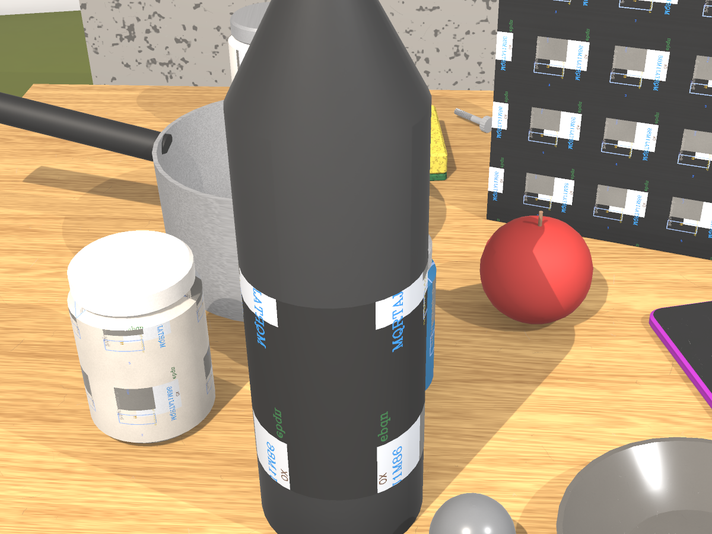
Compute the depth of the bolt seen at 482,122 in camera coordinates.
Around 92.7 centimetres.
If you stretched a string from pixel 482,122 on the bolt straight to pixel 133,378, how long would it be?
Looks like 47.1 centimetres.
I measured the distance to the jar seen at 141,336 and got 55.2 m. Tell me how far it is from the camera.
About 55.2 centimetres, going by the photo. Is 55.2 m a typo?
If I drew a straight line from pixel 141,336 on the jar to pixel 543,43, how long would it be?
Around 34.9 centimetres.
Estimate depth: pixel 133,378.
56.7 centimetres.
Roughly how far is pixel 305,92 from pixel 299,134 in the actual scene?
The distance is about 1.6 centimetres.
